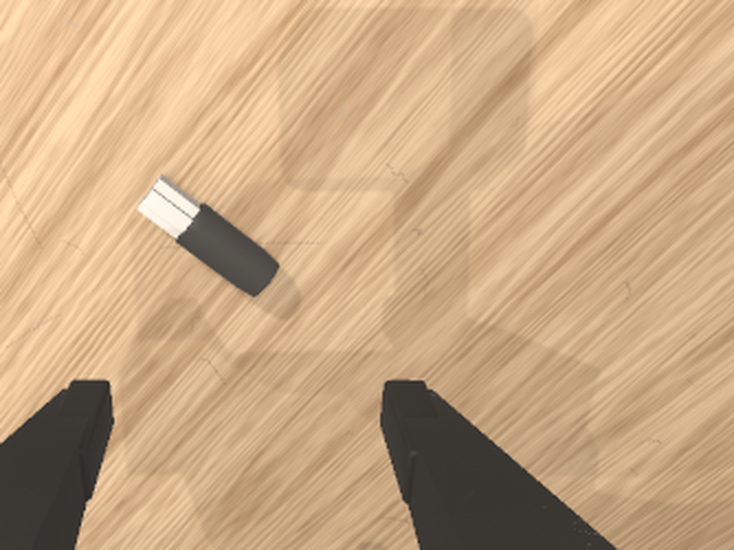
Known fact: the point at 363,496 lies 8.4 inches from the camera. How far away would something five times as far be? 42 inches
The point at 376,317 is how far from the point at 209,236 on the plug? 2.1 inches
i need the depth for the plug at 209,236 6.3 inches
